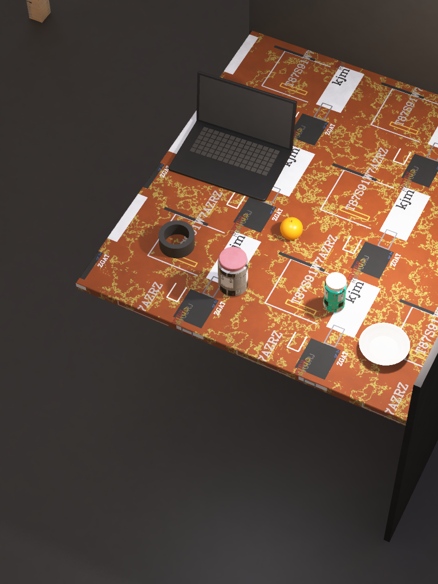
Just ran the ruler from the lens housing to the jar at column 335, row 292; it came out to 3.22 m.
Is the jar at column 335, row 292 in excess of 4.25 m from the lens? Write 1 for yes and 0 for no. 0
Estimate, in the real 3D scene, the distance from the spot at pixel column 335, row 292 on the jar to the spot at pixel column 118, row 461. about 0.9 m
